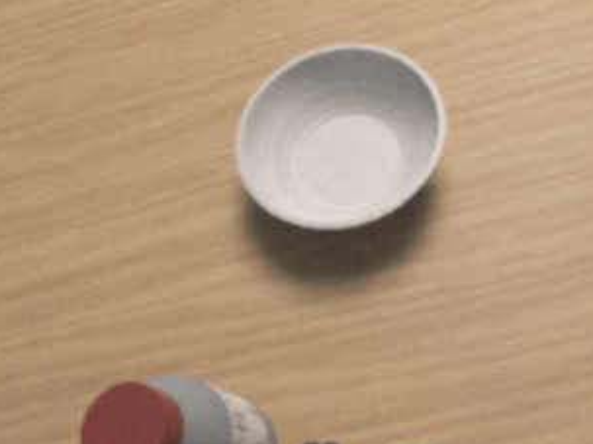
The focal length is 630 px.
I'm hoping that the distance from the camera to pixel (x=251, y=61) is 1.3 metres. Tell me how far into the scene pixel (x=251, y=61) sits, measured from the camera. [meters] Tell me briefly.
It's about 0.383 metres away.

